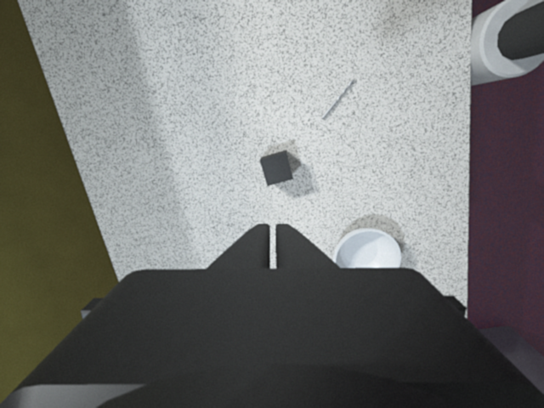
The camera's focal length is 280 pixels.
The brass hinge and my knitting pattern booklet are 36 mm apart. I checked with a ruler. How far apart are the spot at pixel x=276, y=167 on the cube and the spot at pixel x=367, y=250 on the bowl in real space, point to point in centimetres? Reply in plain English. Close to 19.6 centimetres.
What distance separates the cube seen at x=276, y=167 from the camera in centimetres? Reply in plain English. It's roughly 37.3 centimetres from the lens.
